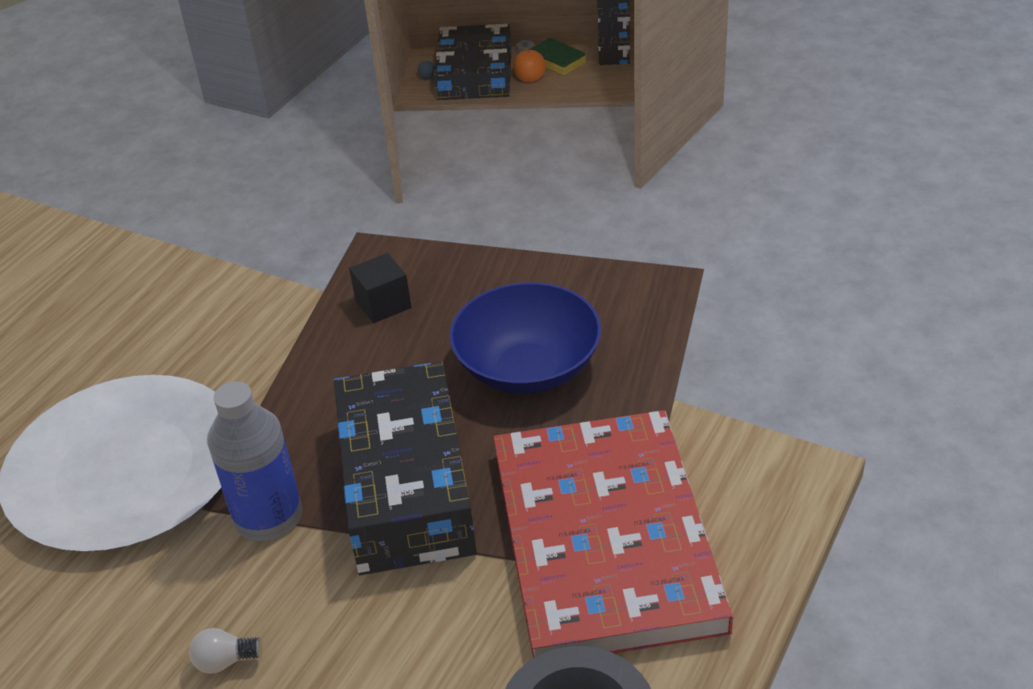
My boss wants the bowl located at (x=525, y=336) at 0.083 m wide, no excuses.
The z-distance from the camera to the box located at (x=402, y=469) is 1.072 m.
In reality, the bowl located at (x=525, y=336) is 0.142 m wide.
